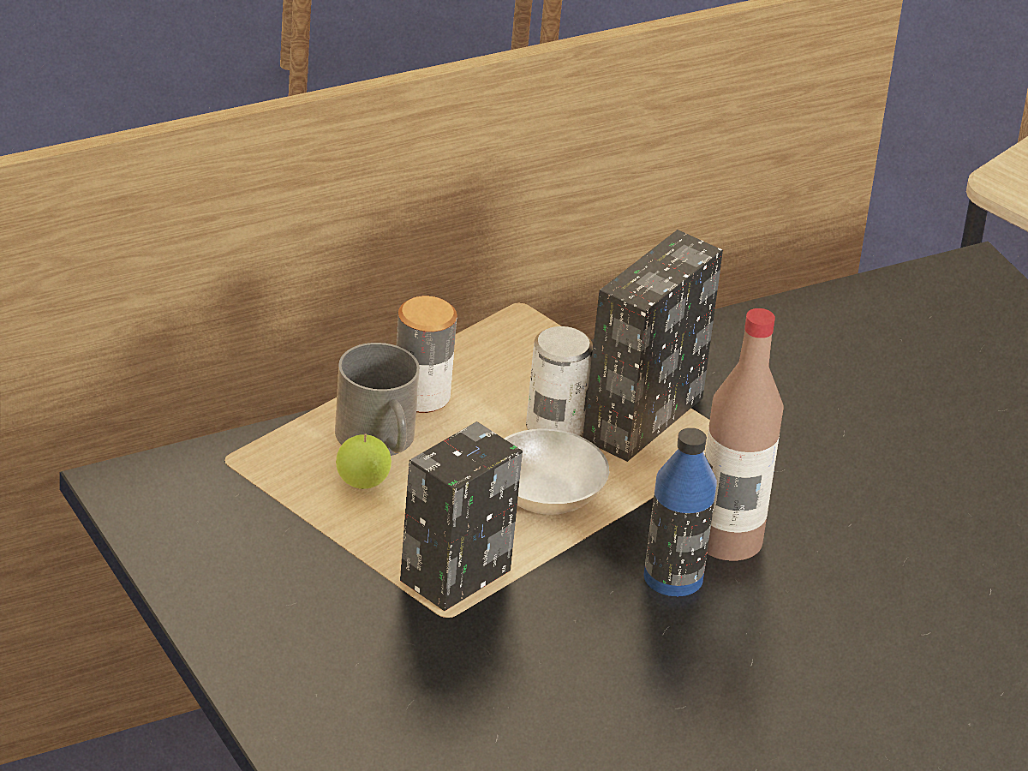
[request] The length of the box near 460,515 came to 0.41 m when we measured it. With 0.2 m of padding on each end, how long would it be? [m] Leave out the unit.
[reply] 0.81
